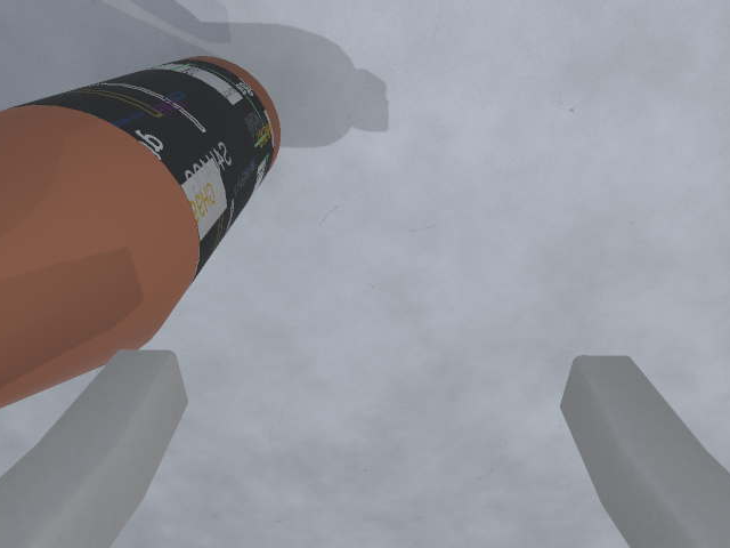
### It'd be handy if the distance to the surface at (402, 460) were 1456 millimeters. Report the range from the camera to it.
About 316 millimeters

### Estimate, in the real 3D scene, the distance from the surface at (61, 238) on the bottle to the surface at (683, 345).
About 294 millimeters

